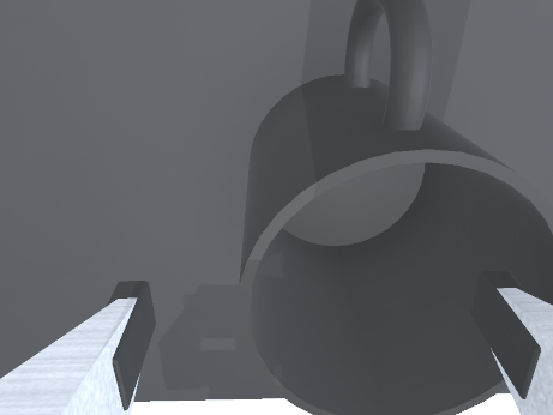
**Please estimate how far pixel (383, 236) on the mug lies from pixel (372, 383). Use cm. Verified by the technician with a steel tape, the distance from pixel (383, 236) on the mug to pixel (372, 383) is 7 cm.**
7 cm

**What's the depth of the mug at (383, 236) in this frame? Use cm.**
approximately 17.2 cm

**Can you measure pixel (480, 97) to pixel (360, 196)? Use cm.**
approximately 5.1 cm

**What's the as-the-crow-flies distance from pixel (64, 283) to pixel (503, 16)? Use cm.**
approximately 18.2 cm

